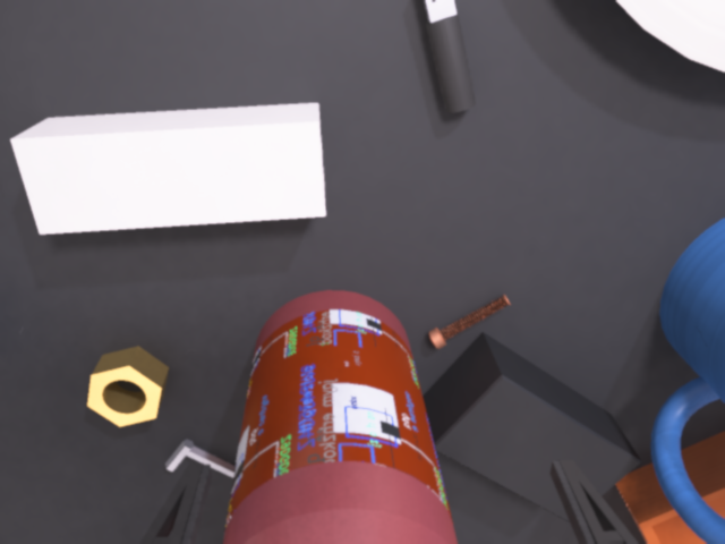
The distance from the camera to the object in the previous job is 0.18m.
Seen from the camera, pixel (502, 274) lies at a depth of 0.23m.
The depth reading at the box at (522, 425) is 0.23m.
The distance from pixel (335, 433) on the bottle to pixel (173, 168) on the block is 0.09m.
